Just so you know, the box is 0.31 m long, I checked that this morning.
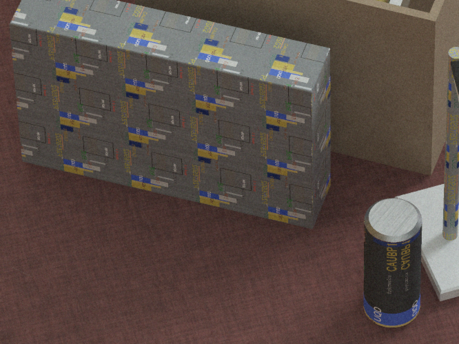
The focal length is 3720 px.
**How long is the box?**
0.31 m.

